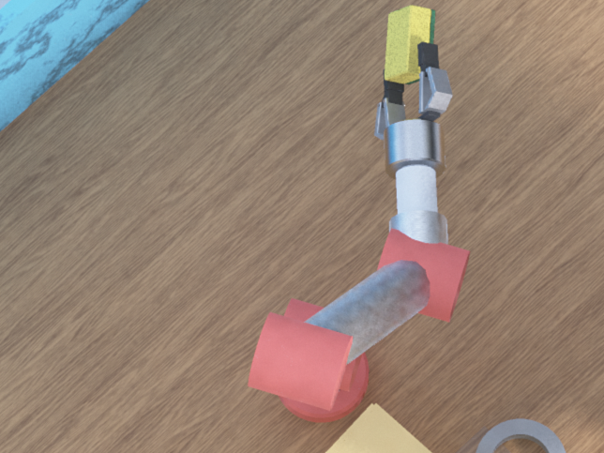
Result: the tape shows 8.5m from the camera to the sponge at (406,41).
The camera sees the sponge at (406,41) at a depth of 8.5m.
